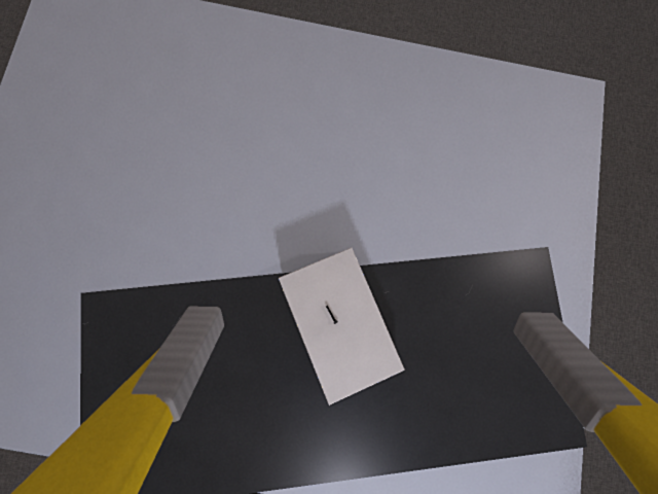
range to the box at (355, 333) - 11.9 inches
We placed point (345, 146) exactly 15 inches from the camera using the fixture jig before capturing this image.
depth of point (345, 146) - 15 inches
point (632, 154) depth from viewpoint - 49.2 inches
